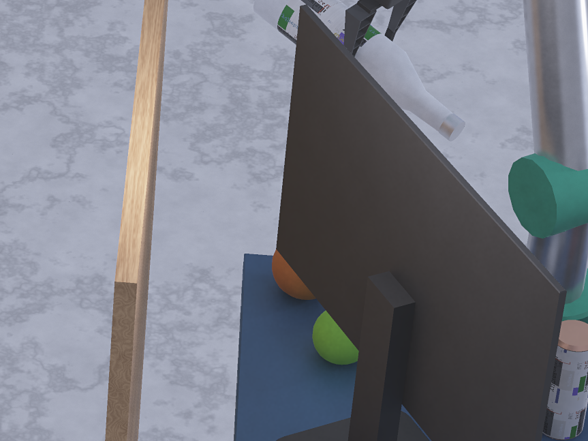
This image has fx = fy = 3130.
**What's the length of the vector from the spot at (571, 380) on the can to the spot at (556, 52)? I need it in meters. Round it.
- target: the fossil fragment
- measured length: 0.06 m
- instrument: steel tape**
0.4

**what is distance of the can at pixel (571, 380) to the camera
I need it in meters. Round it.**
3.4

